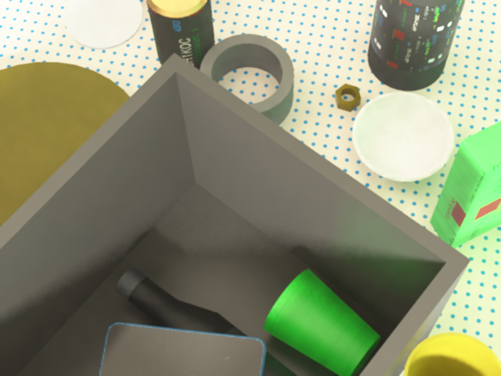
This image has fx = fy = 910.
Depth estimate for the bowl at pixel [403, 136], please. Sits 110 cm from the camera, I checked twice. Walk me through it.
Distance from the camera = 110.0 cm (as stated)
Answer: 110.0 cm
